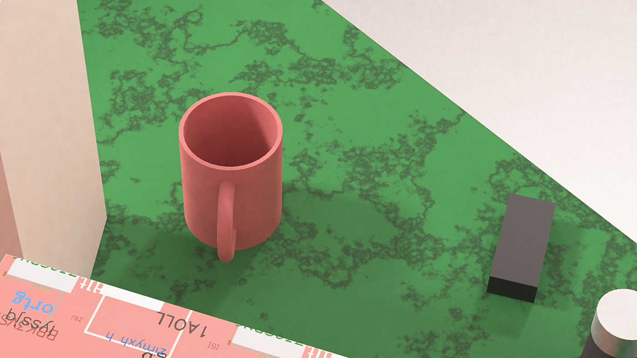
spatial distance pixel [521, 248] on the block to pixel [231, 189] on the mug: 20.5 centimetres.
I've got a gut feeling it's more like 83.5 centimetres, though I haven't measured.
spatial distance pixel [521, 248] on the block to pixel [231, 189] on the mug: 20.5 centimetres.
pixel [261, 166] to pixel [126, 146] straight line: 15.7 centimetres.
